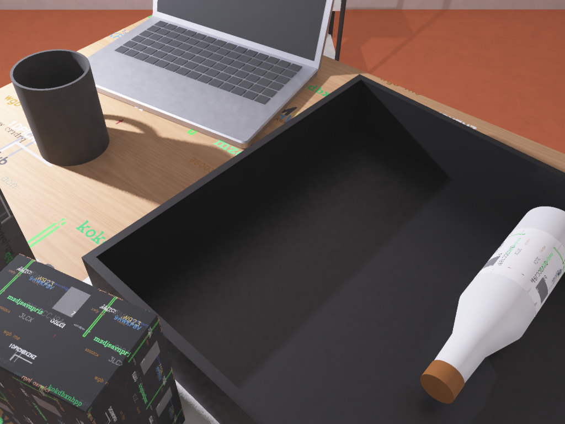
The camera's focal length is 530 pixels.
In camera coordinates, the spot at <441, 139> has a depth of 24.2 inches.
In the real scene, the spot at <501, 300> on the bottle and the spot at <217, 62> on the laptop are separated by 20.9 inches, point to point.
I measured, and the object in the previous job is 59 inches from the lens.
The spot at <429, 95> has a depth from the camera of 88.4 inches.
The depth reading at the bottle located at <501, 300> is 17.6 inches.
